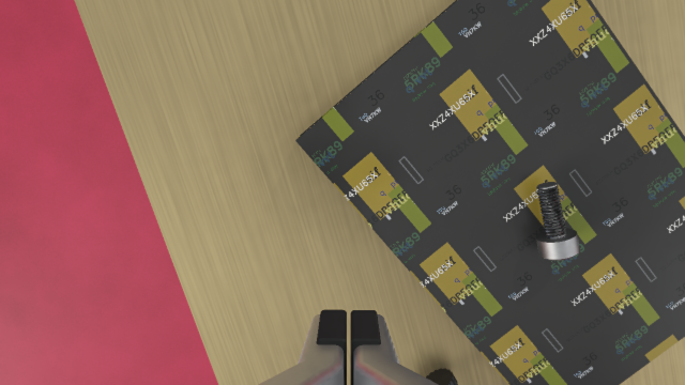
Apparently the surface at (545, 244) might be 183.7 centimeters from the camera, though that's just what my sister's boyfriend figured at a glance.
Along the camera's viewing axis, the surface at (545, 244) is 23.9 centimeters out.
